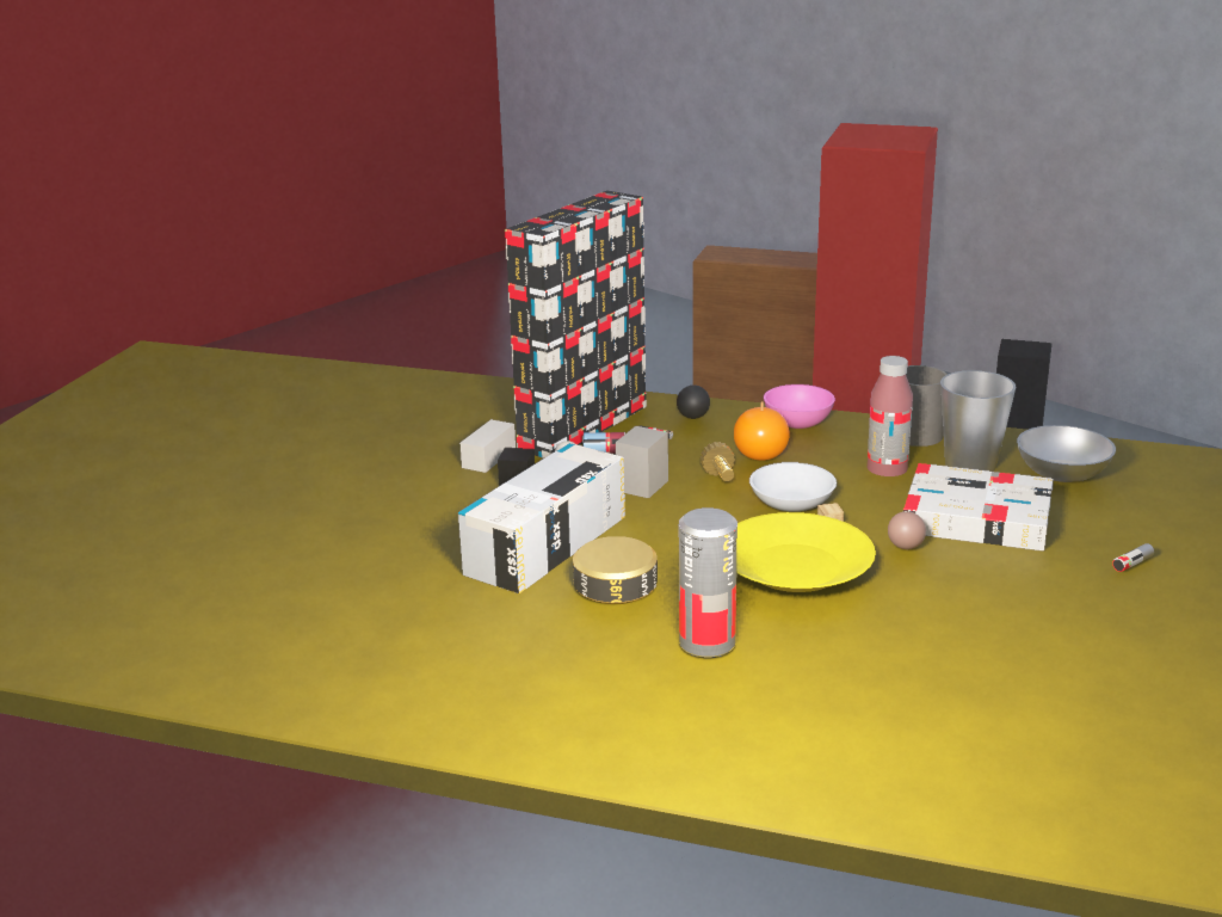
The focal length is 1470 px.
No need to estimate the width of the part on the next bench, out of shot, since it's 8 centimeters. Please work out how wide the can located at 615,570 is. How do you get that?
Distance from the camera ≈ 146.0 cm
Opposite edges: (573, 570), (656, 570)
Size in the image = 656 − 573 = 83 px
True size = distance from the camera × size in the image / focal length = 146.0 × 83 / 1470 = 8.2 cm
